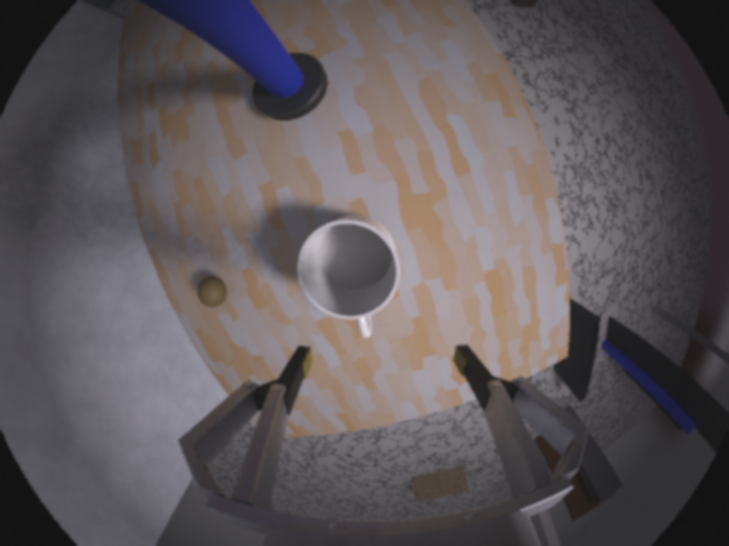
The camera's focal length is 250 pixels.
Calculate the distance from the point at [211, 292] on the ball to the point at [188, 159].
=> 7.5 inches
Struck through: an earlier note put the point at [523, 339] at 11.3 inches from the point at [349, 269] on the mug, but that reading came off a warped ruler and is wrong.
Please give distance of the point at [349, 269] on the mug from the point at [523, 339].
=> 10.7 inches
